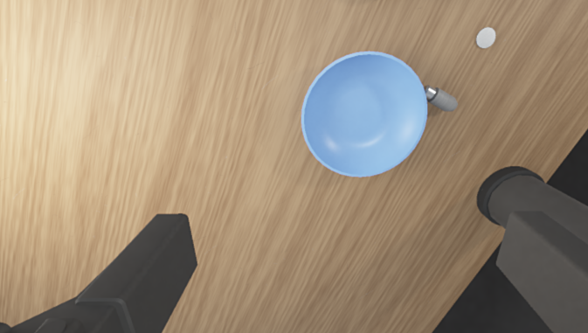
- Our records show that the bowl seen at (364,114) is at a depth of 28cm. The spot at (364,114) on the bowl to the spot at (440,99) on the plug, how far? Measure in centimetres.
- It comes to 7.1 centimetres.
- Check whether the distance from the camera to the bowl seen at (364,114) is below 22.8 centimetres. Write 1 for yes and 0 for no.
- 0
